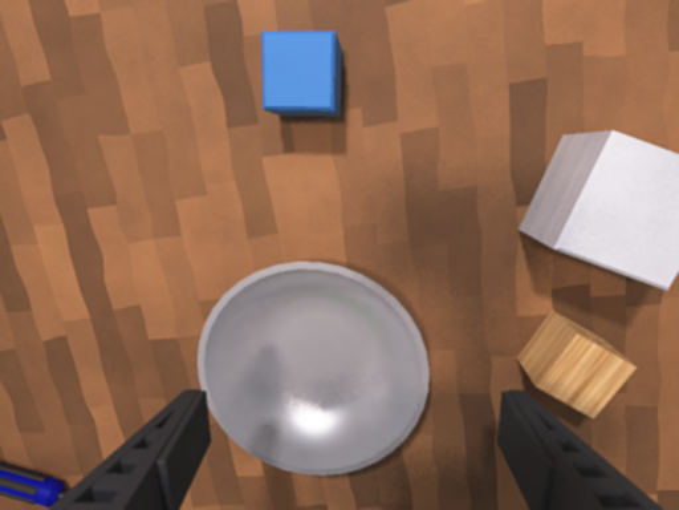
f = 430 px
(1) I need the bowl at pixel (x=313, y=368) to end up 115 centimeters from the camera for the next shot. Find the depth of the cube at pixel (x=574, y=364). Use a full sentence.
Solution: Seen from the camera, the cube at pixel (x=574, y=364) lies at a depth of 17 centimeters.
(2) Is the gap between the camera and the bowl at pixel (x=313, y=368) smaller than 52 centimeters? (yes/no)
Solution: yes
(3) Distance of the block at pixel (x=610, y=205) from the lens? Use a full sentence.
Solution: The camera is separated from the block at pixel (x=610, y=205) by 14 centimeters.
